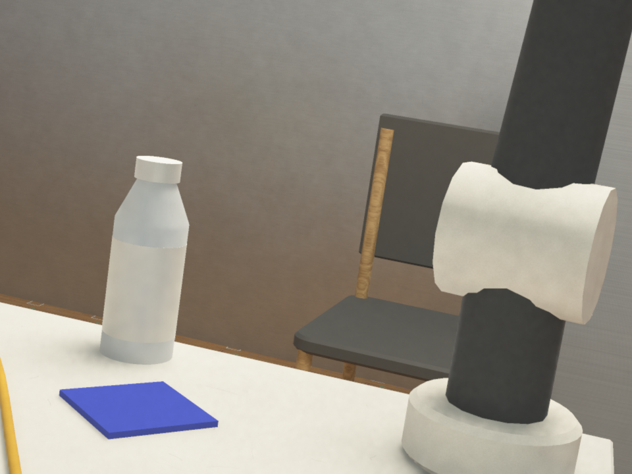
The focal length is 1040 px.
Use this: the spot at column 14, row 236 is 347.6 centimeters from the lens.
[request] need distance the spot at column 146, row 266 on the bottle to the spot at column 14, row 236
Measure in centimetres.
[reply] 294.6
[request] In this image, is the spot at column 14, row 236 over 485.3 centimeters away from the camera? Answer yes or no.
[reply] No
